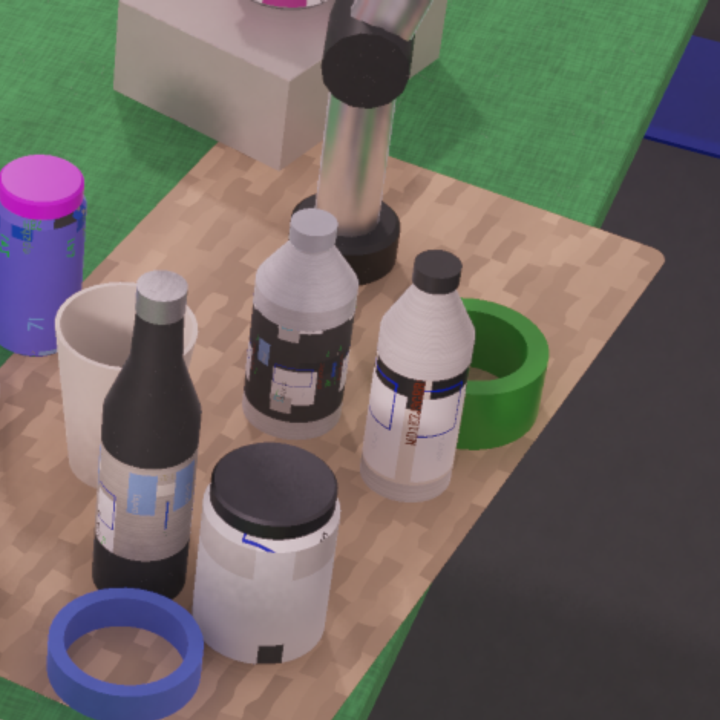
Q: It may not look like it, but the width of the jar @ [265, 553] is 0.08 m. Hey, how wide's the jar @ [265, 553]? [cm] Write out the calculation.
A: Physical size = 8.0 cm (as stated)
There's nothing to calculate: the width is 8.0 cm.
